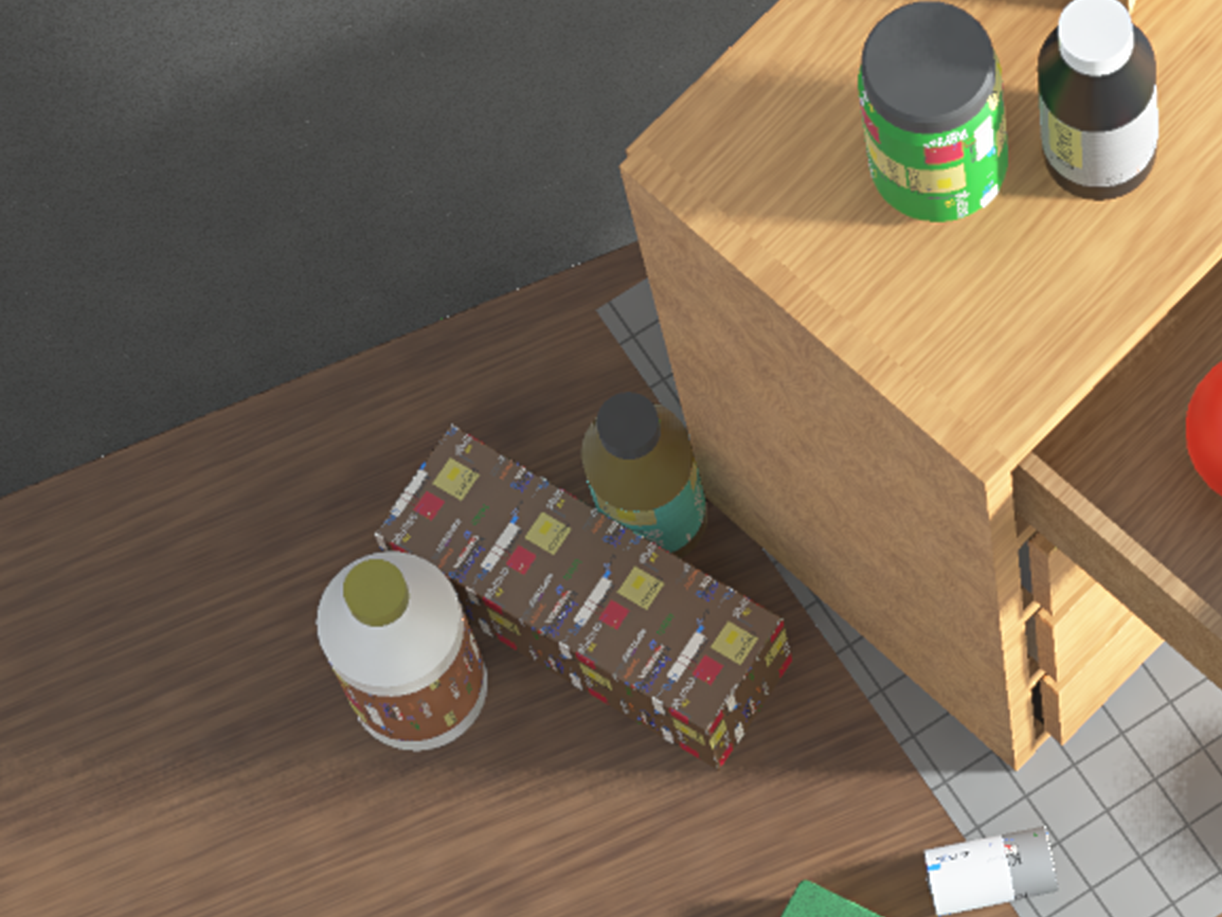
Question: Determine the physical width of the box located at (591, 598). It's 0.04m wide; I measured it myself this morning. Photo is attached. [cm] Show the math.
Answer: Physical size ≈ 4.0 cm (your figure)
There's nothing to calculate: the width is 4.0 cm.
